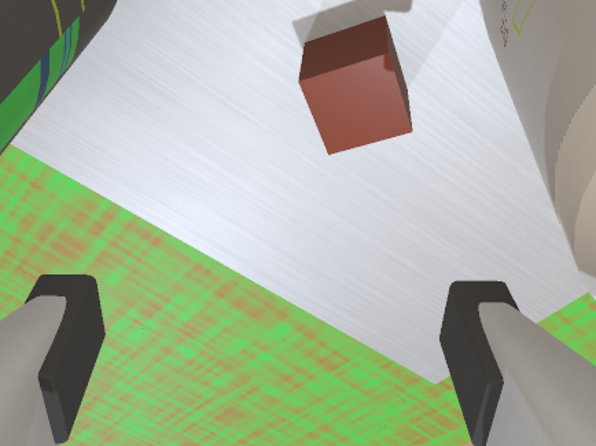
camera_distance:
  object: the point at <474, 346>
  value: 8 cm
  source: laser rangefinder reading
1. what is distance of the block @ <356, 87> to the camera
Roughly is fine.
roughly 14 cm
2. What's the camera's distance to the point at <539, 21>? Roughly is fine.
roughly 10 cm
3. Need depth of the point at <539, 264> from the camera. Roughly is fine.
roughly 19 cm
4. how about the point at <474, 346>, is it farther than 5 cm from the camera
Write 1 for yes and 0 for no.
1
